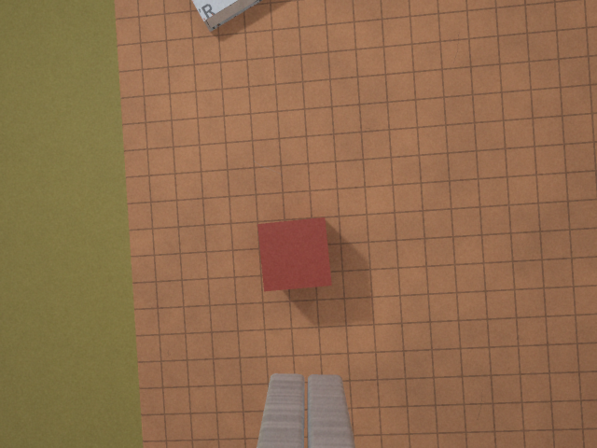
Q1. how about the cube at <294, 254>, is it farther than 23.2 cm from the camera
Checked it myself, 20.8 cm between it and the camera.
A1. no

